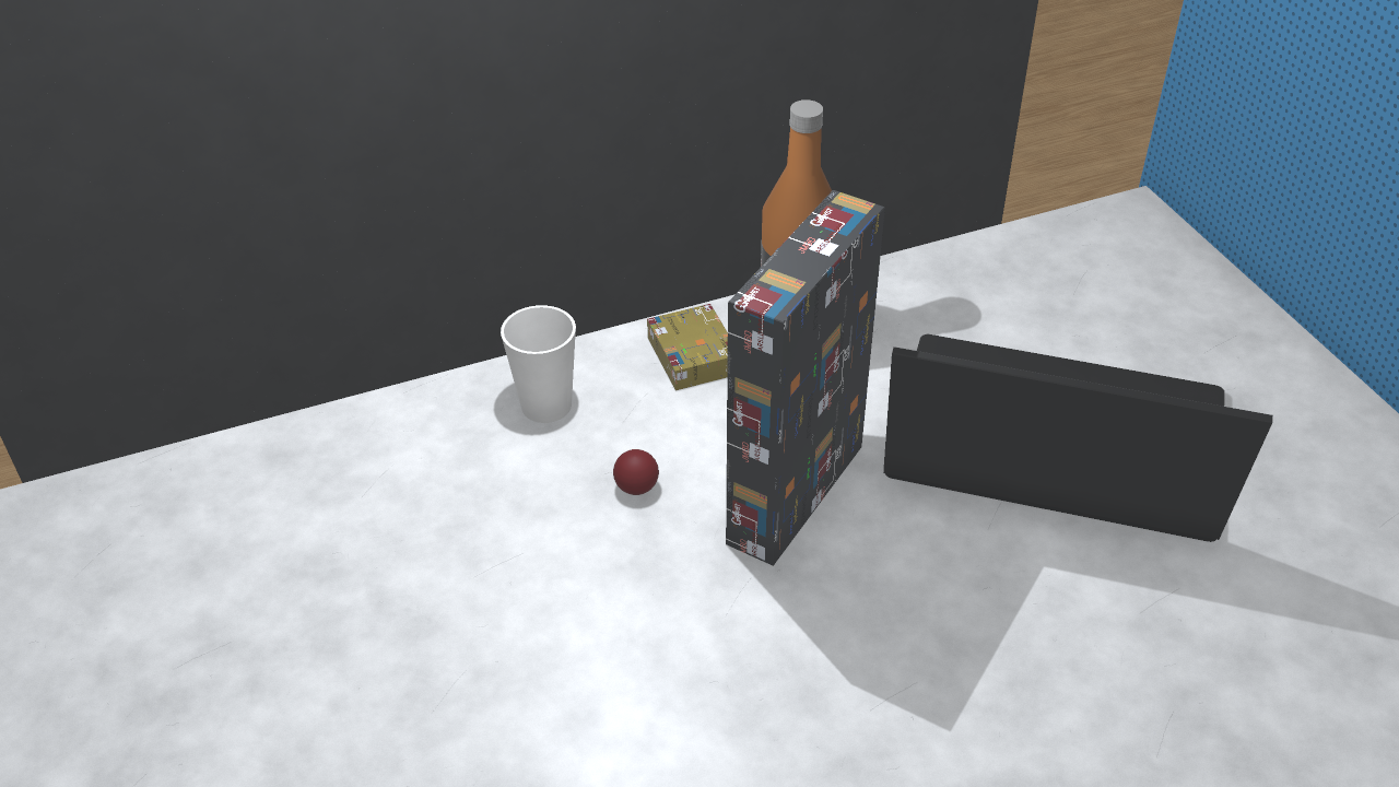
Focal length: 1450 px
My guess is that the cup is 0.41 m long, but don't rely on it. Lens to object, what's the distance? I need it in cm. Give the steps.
True size ≈ 11.5 cm
Edge pixels: (538, 306), (538, 421)
Size in pixels = 421 - 306 = 115 px
Depth = focal length · true size / size in pixels = 1450 · 11.5 / 115 = 145.0 cm
